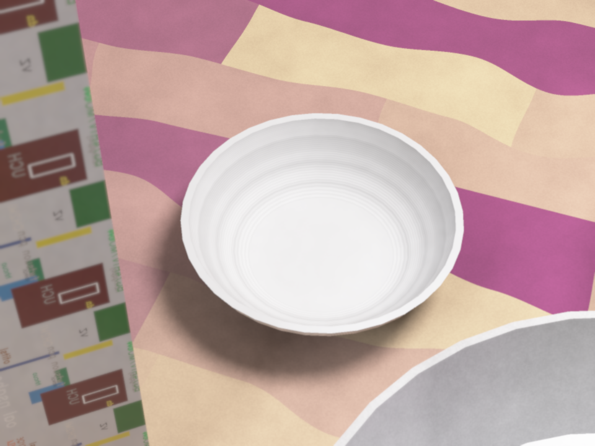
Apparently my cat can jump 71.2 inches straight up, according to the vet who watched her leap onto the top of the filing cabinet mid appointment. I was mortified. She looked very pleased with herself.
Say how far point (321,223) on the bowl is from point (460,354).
It comes to 4.3 inches.
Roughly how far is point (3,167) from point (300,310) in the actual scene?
About 8.4 inches.
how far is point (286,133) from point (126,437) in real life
About 6.5 inches, straight-line.
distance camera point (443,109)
About 23.4 inches from the camera.
